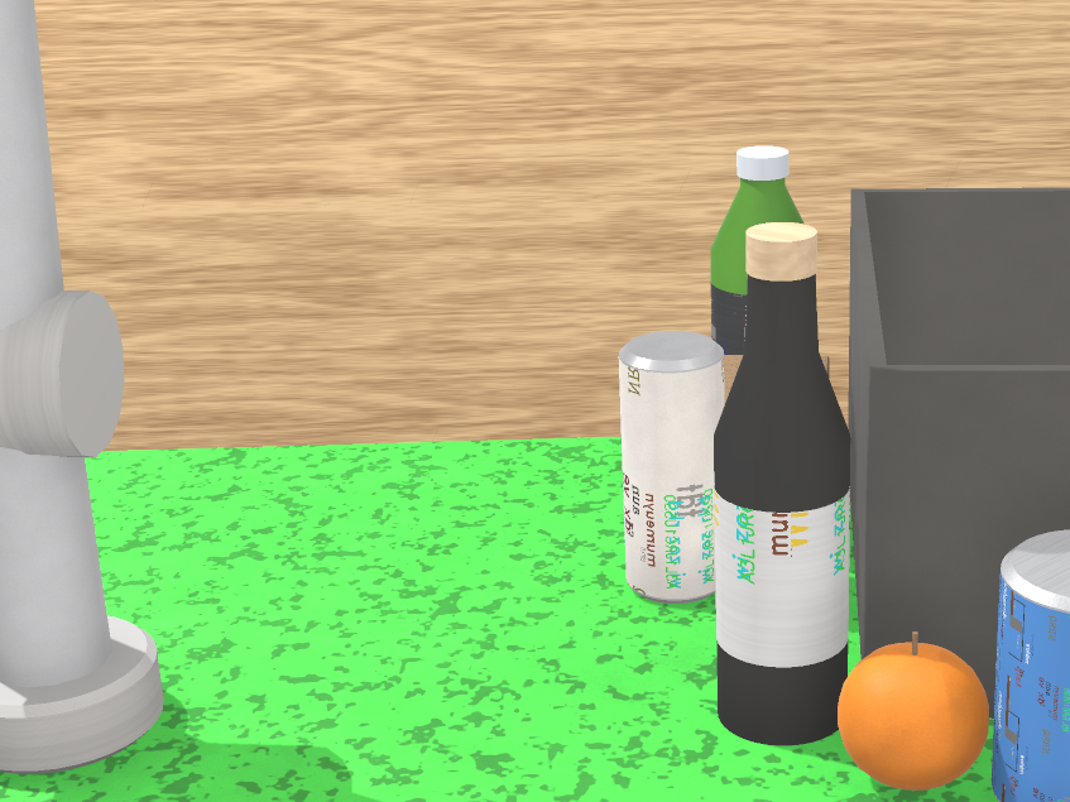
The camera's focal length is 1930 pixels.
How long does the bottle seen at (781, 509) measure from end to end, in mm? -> 236 mm
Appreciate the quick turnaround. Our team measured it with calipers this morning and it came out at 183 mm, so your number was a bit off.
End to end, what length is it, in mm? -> 183 mm
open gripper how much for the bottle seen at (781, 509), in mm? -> 45 mm
